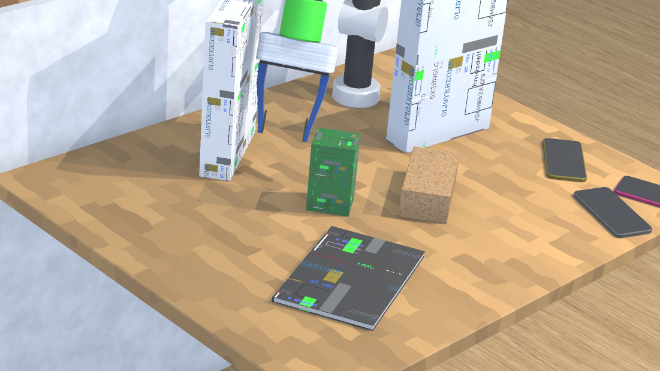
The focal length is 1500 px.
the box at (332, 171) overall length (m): 0.14
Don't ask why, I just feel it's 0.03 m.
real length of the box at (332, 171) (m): 0.14
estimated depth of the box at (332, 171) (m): 2.44
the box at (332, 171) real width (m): 0.08
